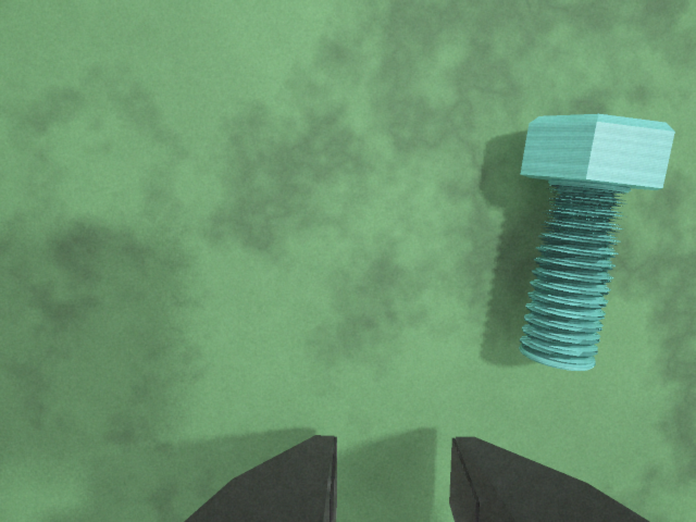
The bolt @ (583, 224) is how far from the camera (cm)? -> Looks like 9.9 cm.
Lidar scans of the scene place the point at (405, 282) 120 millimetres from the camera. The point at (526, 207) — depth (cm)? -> 11.8 cm.
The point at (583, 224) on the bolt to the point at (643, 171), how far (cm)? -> It comes to 1.4 cm.
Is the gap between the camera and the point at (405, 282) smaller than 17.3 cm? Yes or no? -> yes
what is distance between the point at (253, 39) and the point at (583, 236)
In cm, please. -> 8 cm
